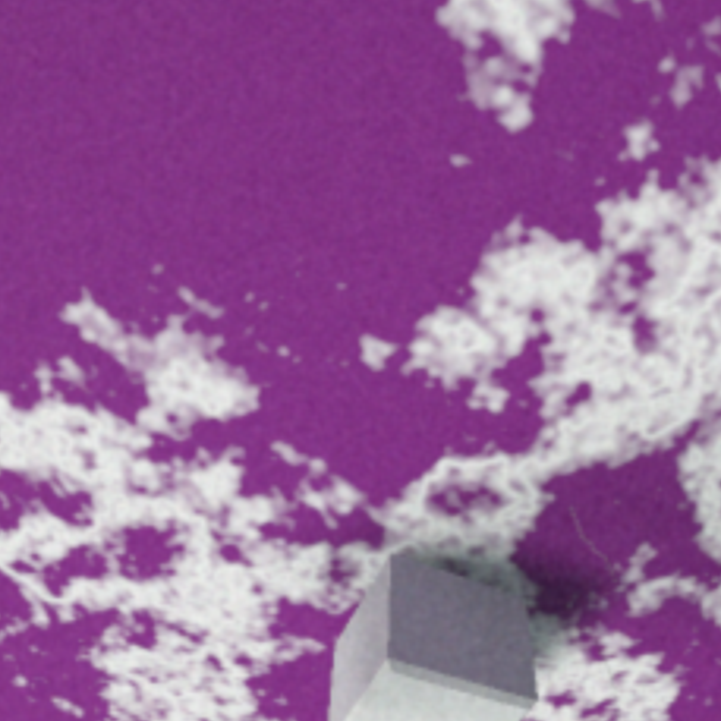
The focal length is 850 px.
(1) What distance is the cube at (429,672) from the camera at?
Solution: Approximately 13.3 centimetres.
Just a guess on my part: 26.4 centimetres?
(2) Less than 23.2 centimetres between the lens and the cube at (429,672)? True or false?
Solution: True.
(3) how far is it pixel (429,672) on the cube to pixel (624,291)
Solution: Approximately 6.9 centimetres.
